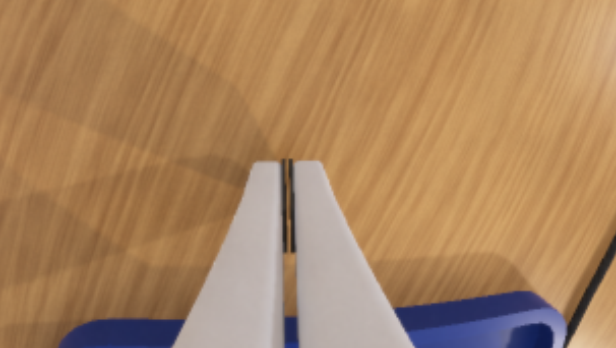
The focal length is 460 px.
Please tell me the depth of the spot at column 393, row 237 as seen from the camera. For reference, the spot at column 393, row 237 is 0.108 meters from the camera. 0.108 meters
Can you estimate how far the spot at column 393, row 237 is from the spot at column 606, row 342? ~0.12 meters
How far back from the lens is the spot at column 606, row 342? ~0.149 meters
